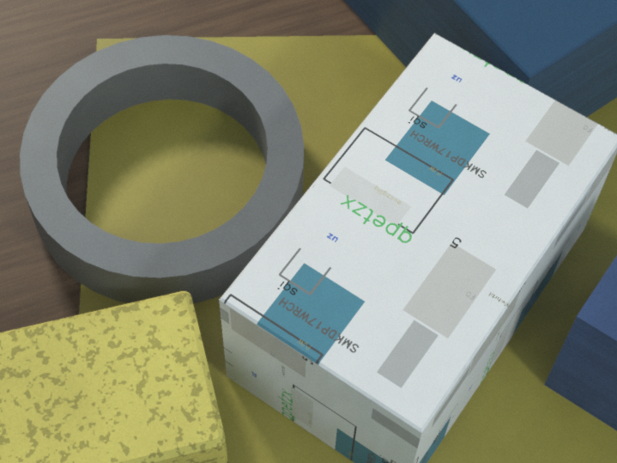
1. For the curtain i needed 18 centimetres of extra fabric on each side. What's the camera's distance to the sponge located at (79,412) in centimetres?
41 centimetres
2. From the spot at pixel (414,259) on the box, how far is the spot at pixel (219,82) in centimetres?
13 centimetres
